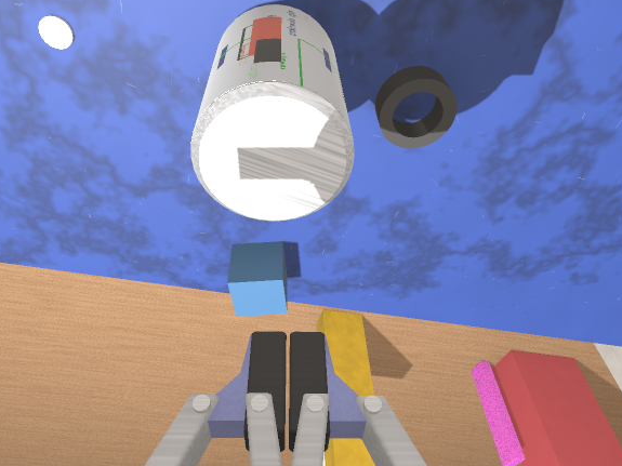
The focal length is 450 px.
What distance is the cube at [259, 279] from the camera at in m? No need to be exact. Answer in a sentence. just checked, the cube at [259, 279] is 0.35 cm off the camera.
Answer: Roughly 0.35 m. The 0.35 cm figure must have the wrong number or unit.
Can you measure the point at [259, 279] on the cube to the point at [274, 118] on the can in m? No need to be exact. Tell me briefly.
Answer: Approximately 0.19 m.
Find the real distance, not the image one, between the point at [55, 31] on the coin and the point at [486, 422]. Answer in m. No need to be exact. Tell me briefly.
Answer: Around 2.72 m, point to point.
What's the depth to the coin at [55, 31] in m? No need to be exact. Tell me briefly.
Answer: Approximately 0.26 m.
